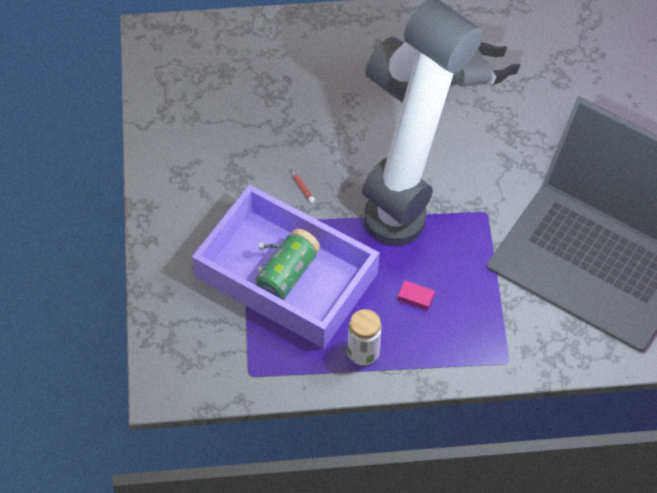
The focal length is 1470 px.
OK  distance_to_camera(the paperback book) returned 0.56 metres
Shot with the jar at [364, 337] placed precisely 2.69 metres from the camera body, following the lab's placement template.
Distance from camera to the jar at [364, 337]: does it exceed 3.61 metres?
nope
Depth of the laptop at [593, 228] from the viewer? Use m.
approximately 2.94 metres
